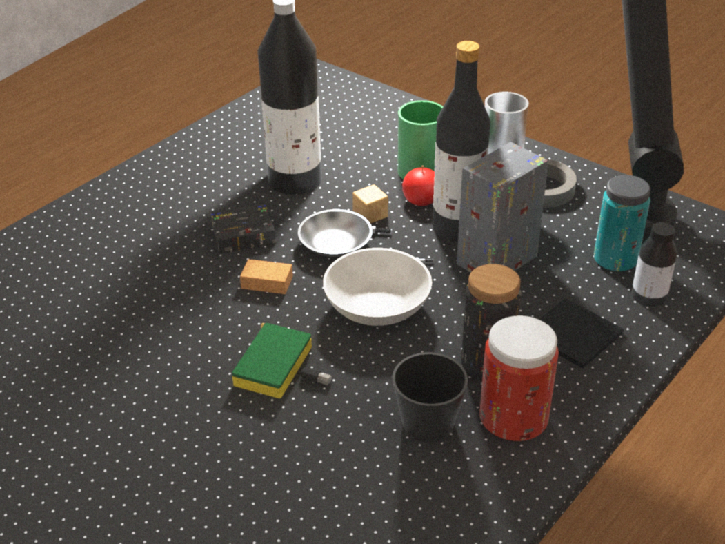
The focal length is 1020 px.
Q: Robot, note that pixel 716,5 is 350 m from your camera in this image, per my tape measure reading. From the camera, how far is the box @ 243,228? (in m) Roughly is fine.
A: about 1.5 m
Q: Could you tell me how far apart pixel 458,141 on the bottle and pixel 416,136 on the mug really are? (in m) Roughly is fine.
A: about 0.2 m
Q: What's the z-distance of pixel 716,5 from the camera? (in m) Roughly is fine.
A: Roughly 4 m. The 350 m figure must have the wrong number or unit.
